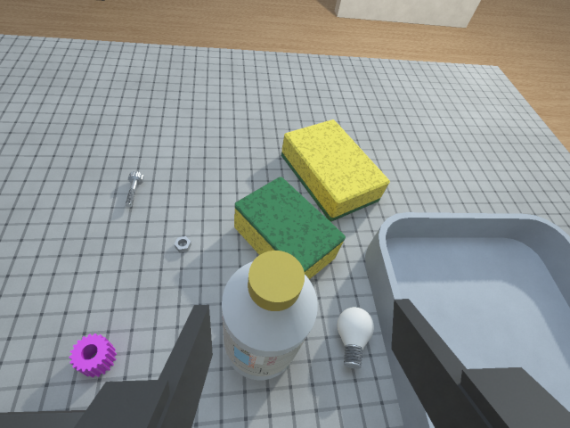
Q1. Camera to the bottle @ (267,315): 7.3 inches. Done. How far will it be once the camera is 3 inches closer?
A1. 4.3 inches

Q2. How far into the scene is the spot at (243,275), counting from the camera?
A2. about 8 inches

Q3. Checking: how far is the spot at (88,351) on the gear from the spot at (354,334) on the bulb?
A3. about 7.8 inches

